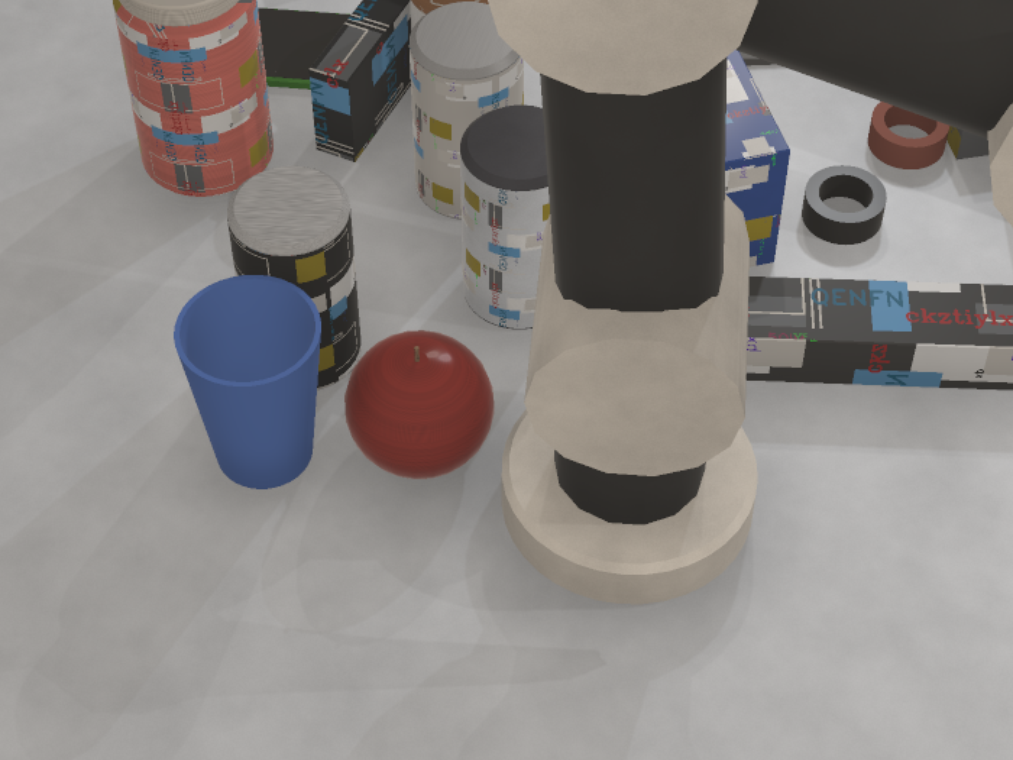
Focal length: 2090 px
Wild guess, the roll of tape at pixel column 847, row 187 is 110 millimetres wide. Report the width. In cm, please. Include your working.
Depth ≈ 124.0 cm
Endpoints: (803, 197), (883, 213)
Size in the image = √((883 - 803)² + (213 - 197)²) = 82 px
Actual size = depth · size in the image / focal length = 124.0 · 82 / 2090 = 4.9 cm
